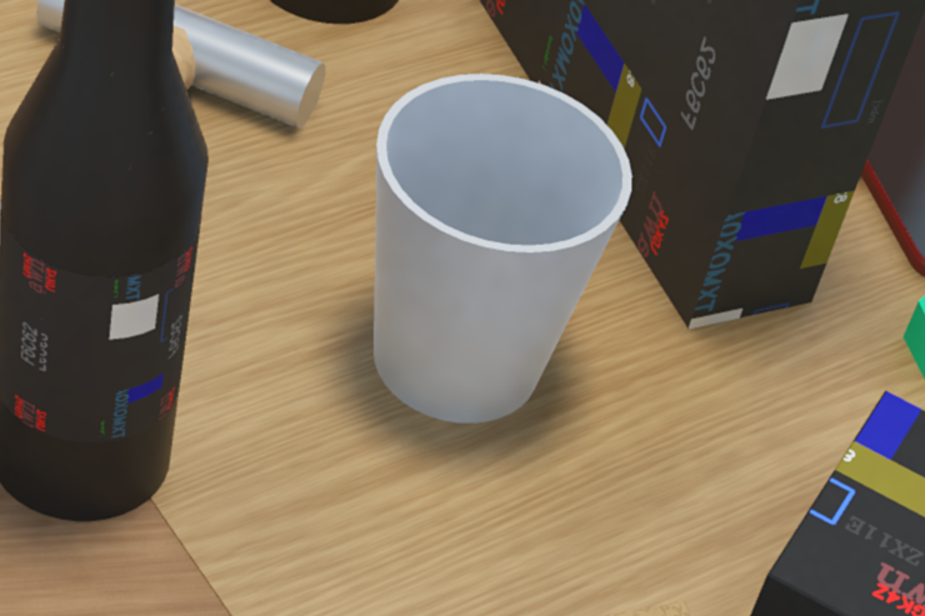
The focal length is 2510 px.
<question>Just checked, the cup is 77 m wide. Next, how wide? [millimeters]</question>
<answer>That 77 m doesn't fit this picture. I'd estimate 77mm.</answer>
